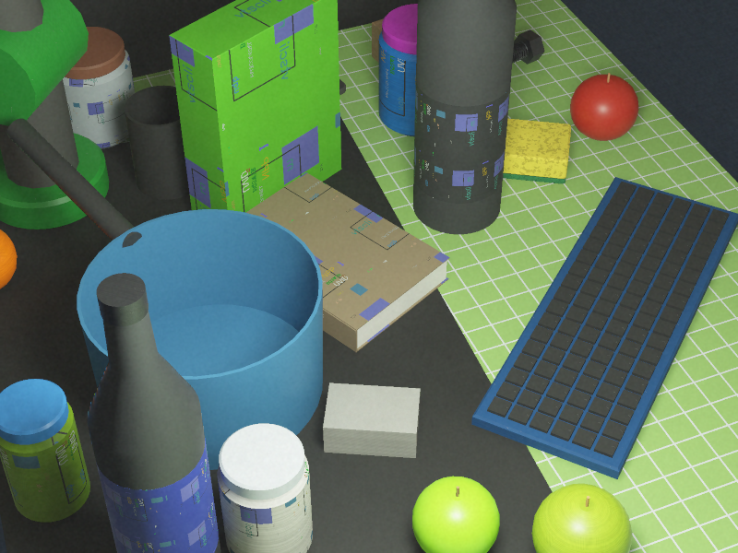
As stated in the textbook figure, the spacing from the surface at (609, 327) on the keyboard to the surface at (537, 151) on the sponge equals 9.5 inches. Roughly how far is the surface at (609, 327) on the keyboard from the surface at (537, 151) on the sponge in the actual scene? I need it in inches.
9.5 inches.
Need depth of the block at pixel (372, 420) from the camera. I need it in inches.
About 42.6 inches.
